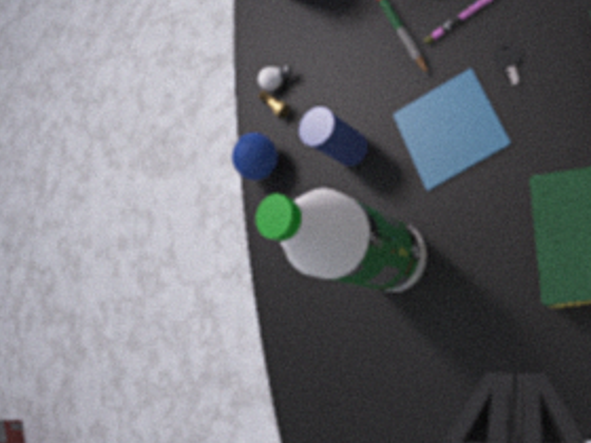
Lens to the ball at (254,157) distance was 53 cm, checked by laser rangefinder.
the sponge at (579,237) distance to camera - 37 cm
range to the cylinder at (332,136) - 47 cm
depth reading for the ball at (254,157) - 53 cm
